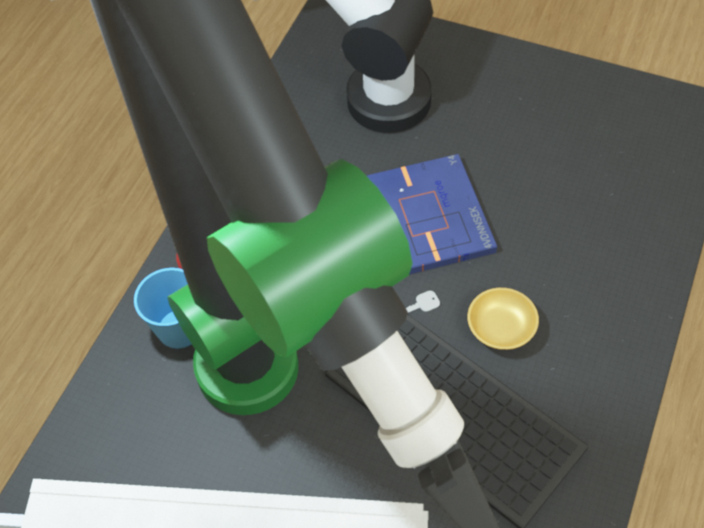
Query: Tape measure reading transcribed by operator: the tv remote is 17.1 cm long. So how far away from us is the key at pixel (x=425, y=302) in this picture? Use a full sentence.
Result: In camera coordinates, the key at pixel (x=425, y=302) has a depth of 129.2 cm.
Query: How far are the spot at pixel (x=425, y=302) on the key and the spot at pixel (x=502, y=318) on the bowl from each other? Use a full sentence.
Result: Going straight from the spot at pixel (x=425, y=302) on the key to the spot at pixel (x=502, y=318) on the bowl covers 10.1 cm.
